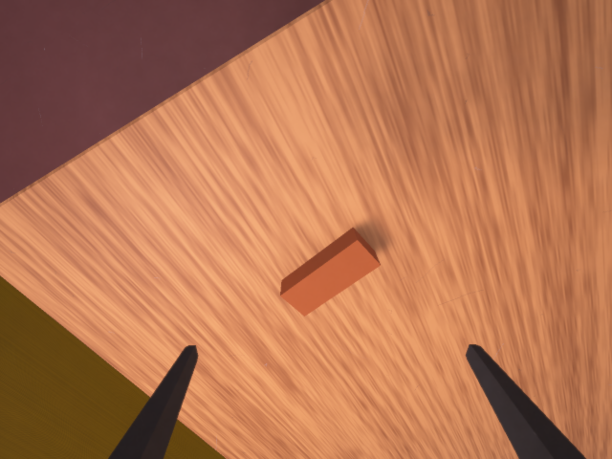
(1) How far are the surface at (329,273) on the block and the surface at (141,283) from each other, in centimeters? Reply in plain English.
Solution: It's about 15.2 centimetres.
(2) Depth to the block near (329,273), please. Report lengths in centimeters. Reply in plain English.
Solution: It's about 20.8 centimetres away.
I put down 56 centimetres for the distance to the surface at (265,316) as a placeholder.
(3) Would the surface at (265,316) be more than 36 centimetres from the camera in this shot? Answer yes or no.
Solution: No
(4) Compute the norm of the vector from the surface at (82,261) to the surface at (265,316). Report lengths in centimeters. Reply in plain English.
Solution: Looks like 14.8 centimetres.
